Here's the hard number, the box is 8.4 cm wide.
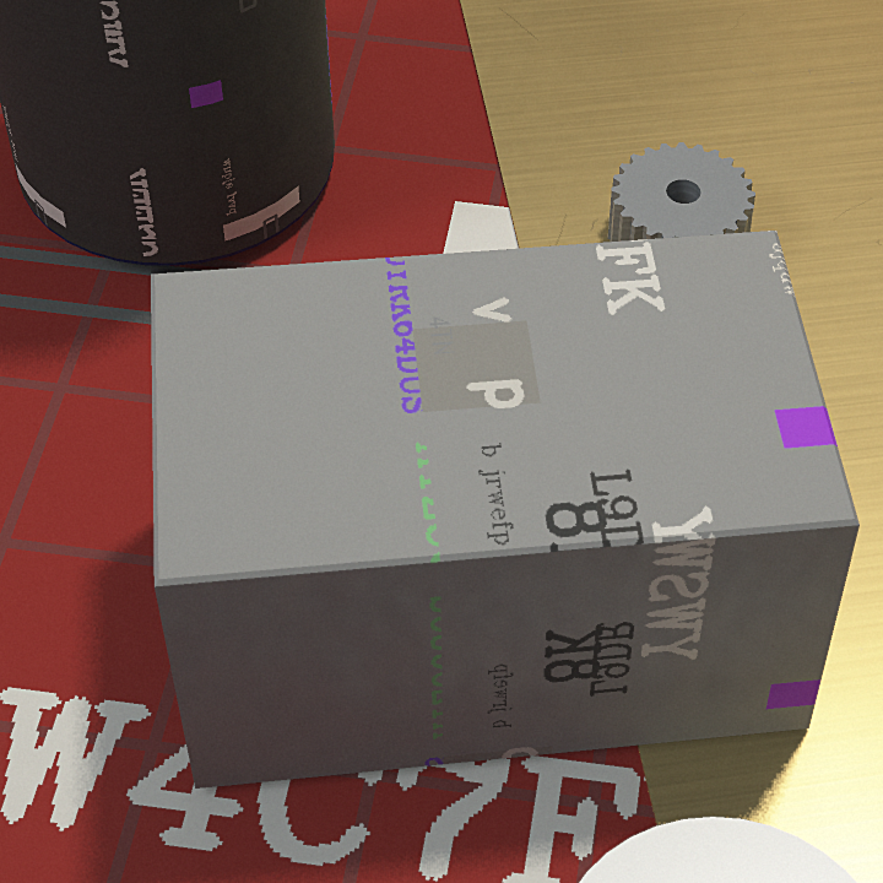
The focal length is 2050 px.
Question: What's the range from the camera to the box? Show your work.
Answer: True size = 8.4 cm, as given
Endpoints: (153, 532), (848, 483)
Size in the image = √((848 - 153)² + (532 - 483)²) = 697 px
Depth = focal length · true size / size in the image = 2050 · 8.4 / 697 = 24.7 cm
